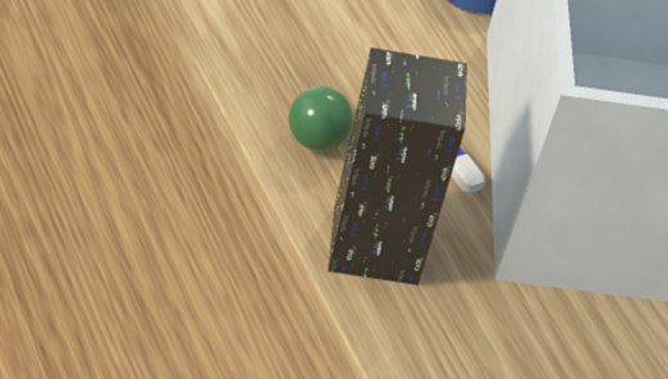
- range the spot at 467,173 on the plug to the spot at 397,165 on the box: 0.19 meters
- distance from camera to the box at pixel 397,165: 1.24 meters
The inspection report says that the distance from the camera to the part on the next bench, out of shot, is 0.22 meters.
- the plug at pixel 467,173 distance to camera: 1.42 meters
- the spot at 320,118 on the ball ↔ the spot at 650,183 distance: 0.29 meters
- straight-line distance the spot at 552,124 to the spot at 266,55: 0.36 meters
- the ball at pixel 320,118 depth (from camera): 1.38 meters
